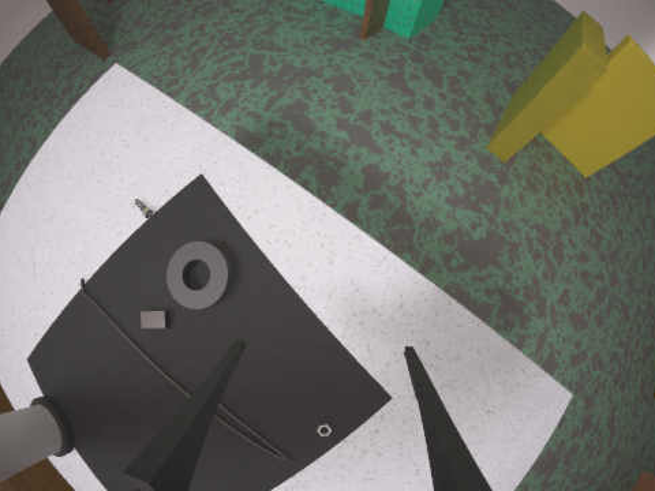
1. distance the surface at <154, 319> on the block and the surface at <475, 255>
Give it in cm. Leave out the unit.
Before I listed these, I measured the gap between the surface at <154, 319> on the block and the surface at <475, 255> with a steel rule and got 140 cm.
140
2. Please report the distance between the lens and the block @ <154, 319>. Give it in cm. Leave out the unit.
32.8
